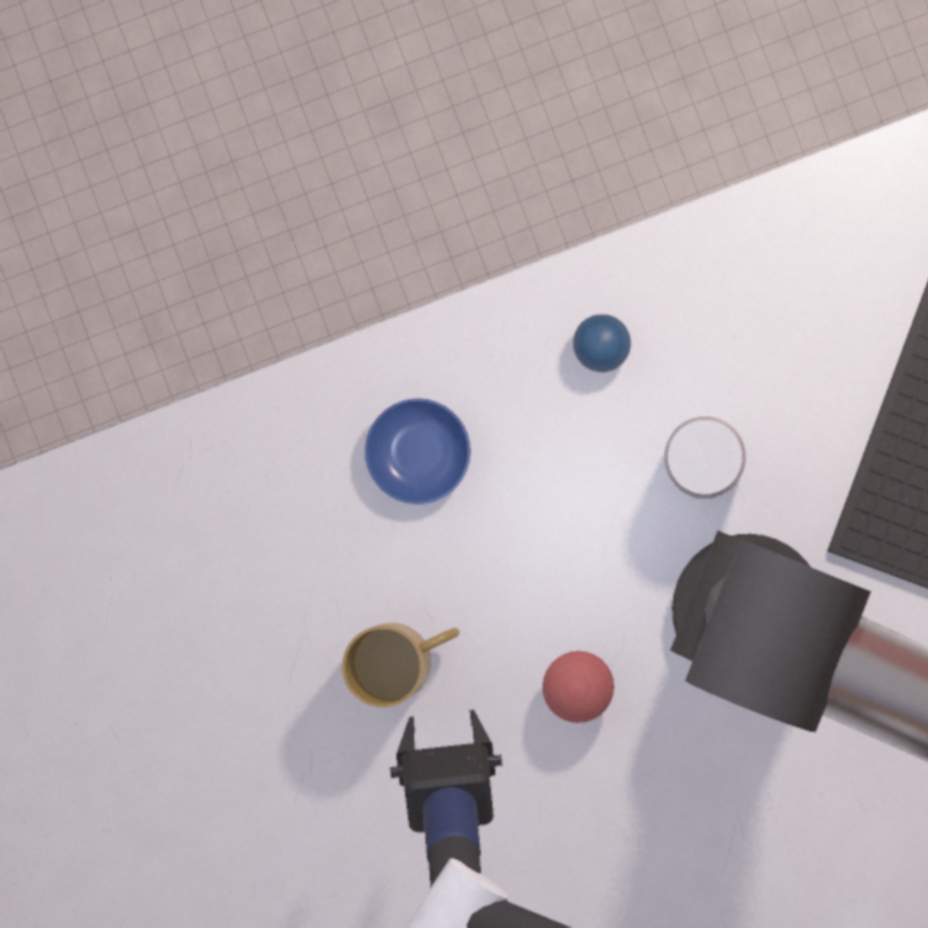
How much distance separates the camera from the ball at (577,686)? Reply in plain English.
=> About 9.3 feet.
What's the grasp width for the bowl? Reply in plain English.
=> It measures about 0.3 feet.
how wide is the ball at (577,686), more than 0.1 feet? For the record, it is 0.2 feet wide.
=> Yes
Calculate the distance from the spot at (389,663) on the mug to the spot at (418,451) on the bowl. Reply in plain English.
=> Straight line: 0.6 feet.
